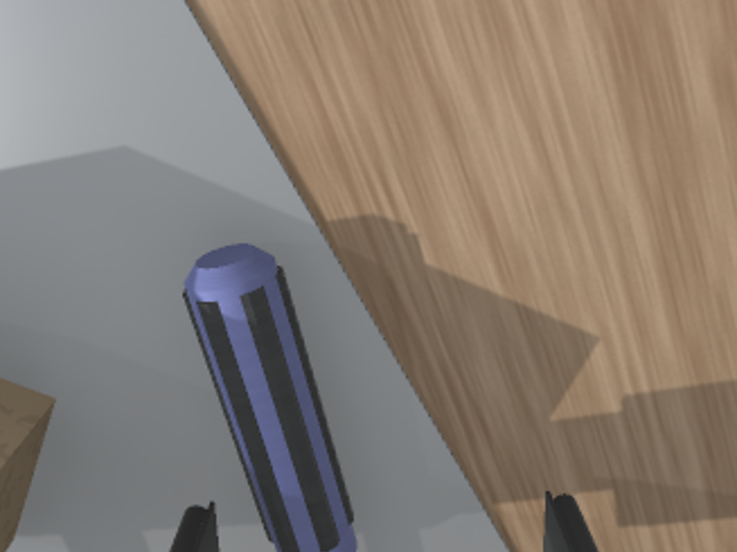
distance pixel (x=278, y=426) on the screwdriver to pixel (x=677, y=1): 10.3 centimetres
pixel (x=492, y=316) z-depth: 15.6 centimetres
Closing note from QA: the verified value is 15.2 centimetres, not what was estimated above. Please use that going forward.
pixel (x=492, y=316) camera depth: 15.2 centimetres
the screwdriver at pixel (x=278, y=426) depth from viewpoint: 14.4 centimetres
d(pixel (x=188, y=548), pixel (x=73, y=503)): 4.6 centimetres
